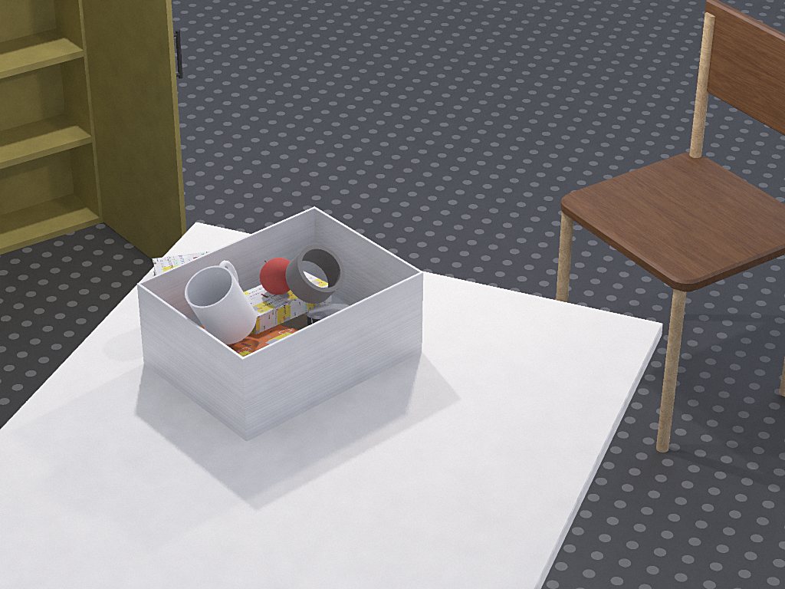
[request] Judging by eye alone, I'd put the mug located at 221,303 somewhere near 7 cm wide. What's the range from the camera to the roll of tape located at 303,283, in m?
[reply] 3.13
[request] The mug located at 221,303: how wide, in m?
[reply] 0.09
